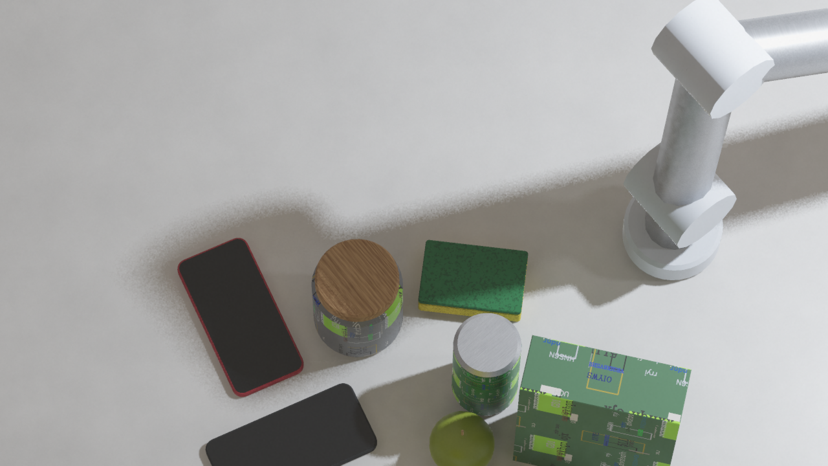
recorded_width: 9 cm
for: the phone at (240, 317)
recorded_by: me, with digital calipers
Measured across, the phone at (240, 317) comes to 9 cm.
